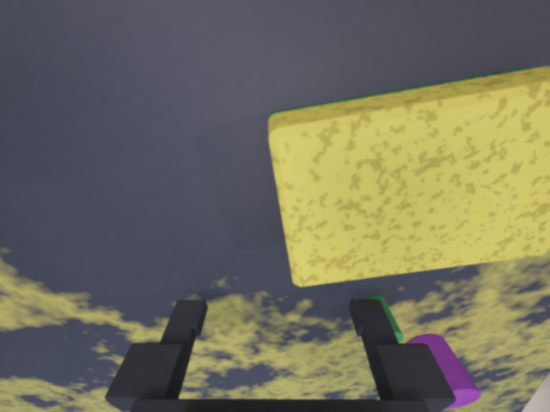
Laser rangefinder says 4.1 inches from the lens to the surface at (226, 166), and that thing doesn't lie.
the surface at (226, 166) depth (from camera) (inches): 4.1
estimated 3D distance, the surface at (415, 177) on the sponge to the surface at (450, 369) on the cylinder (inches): 7.7
